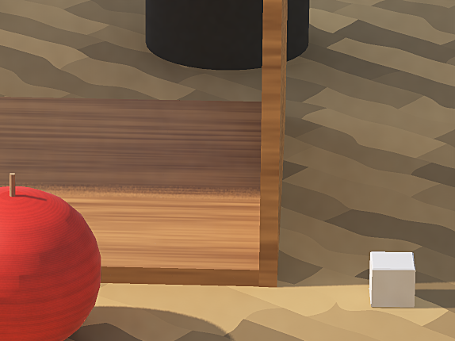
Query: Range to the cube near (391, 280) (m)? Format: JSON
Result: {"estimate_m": 1.55}
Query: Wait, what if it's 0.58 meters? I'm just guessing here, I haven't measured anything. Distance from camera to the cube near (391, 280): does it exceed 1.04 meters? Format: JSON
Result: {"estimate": true}
